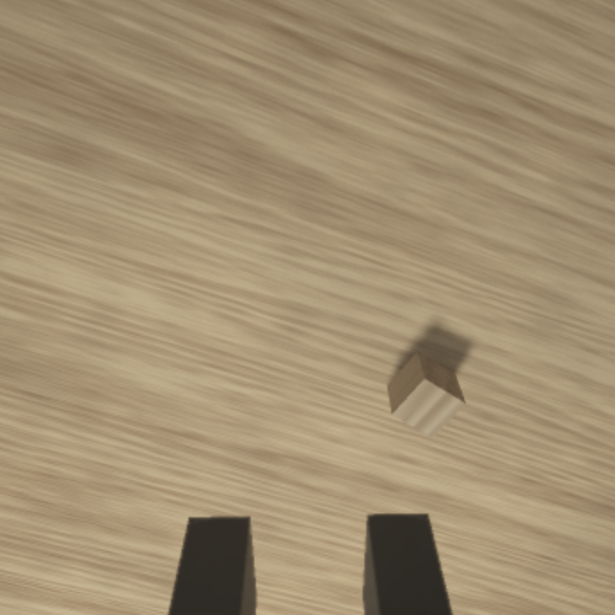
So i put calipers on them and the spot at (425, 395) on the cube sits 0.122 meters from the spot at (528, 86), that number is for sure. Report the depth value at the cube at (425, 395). 0.249 meters
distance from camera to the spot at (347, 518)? 0.311 meters
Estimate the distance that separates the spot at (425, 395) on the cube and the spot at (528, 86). 0.122 meters
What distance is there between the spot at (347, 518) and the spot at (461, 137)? 0.197 meters
